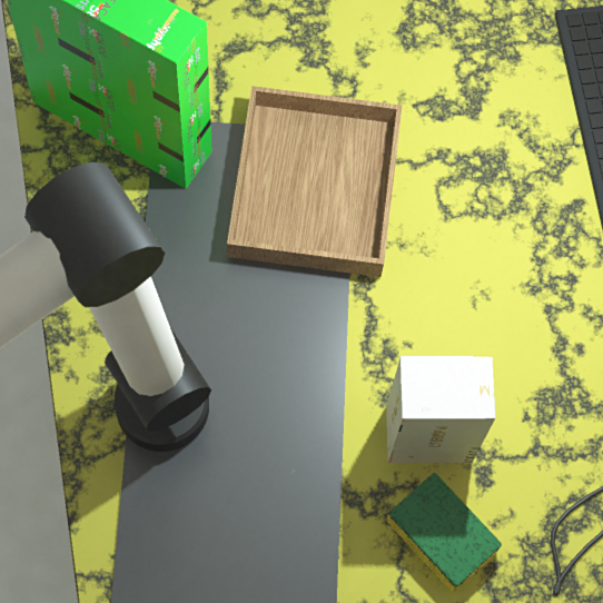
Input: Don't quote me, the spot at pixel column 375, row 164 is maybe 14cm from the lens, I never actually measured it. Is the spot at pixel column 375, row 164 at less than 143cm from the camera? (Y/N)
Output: N
